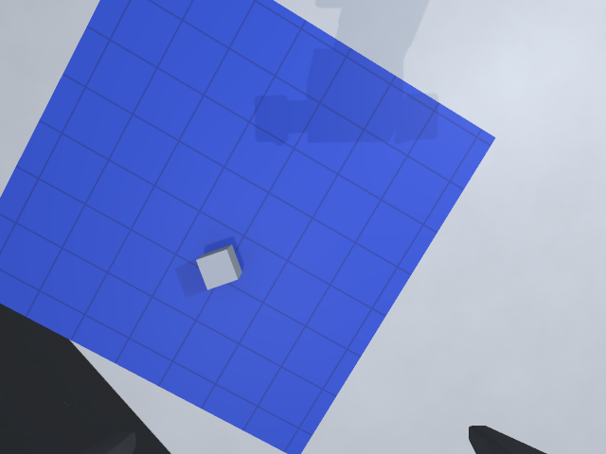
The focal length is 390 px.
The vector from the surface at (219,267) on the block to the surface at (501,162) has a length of 31.9 cm.
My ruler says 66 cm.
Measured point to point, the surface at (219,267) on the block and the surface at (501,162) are 66 cm apart.
